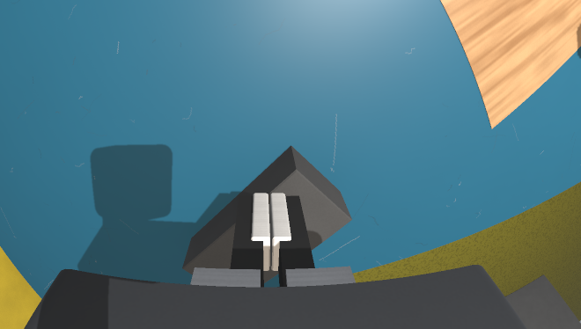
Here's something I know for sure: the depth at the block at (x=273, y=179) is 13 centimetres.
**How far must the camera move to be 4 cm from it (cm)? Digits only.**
9

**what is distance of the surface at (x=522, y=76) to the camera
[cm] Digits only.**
13.5

